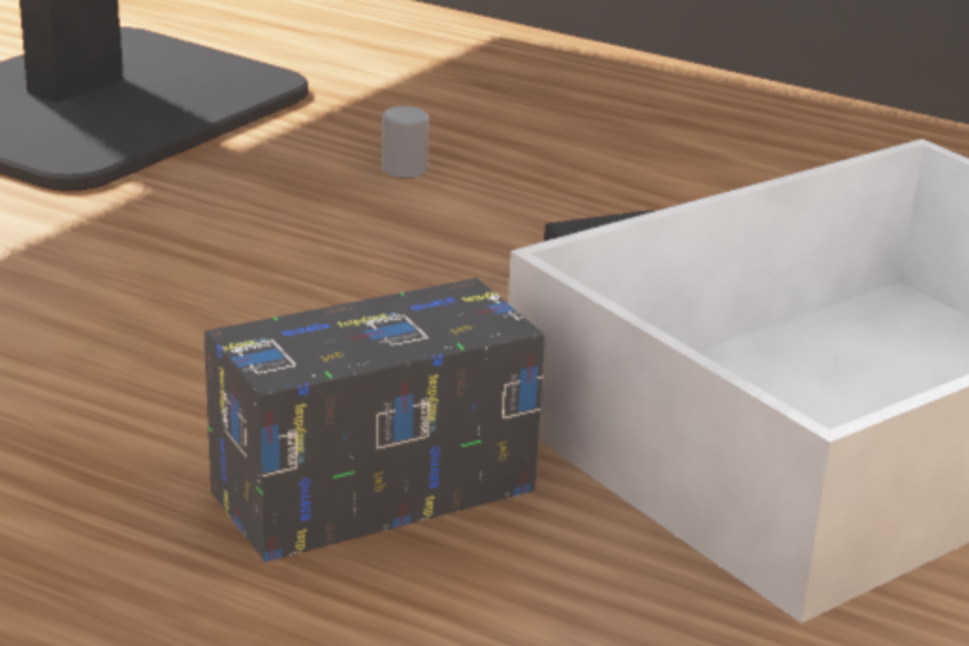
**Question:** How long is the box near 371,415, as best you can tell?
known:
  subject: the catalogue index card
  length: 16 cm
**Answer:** approximately 13.3 cm

